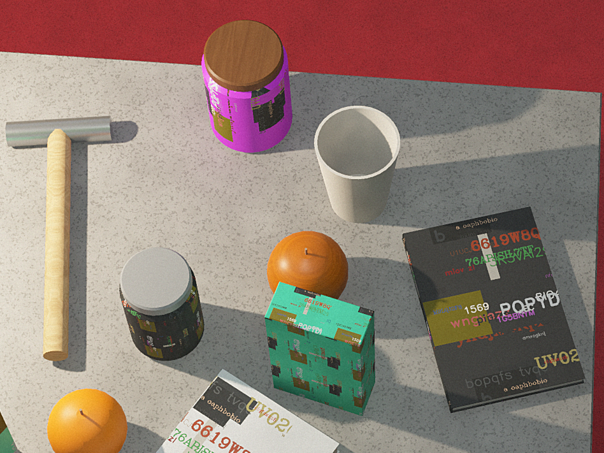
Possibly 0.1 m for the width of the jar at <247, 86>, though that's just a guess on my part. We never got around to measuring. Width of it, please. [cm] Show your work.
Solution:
Depth: about 190.1 cm
Edge pixels: (205, 90), (289, 81)
Size in the image = sqrt((289 - 205)^2 + (90 - 81)^2) = 84 px
Focal length: about 1850 px
Real size = depth * size in the image / focal length = 190.1 * 84 / 1850 = 8.6 cm
